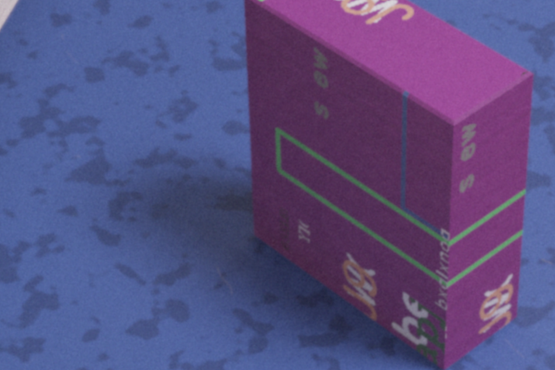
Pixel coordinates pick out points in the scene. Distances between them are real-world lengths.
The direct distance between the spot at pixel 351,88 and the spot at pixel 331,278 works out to 6.8 cm.
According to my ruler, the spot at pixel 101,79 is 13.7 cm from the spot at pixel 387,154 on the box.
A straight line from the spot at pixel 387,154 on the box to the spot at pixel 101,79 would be 13.7 cm long.
